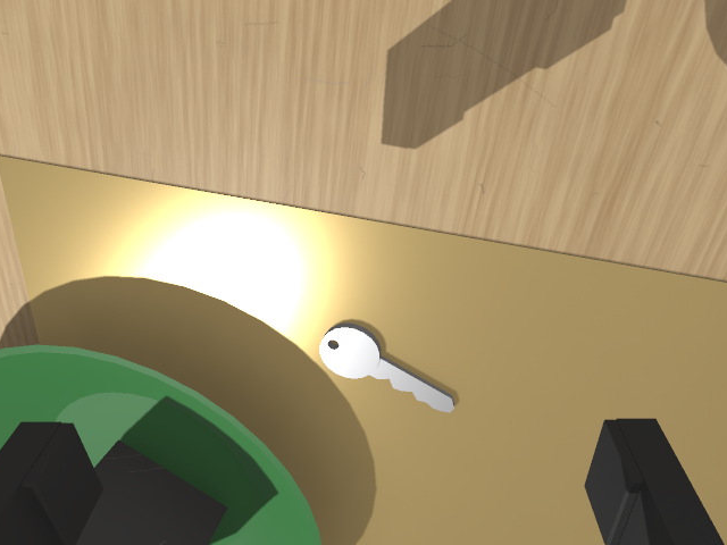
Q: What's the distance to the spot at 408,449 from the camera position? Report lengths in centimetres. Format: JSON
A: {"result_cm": 20.9}
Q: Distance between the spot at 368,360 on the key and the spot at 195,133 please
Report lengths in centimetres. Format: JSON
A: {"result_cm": 9.4}
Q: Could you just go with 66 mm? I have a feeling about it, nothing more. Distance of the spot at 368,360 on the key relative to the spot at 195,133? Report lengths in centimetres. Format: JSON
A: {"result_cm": 9.4}
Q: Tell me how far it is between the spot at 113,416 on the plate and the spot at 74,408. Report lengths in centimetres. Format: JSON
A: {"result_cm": 1.8}
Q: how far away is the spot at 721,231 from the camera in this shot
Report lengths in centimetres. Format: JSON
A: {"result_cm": 14.7}
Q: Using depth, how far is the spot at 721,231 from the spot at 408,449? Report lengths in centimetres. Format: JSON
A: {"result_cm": 13.2}
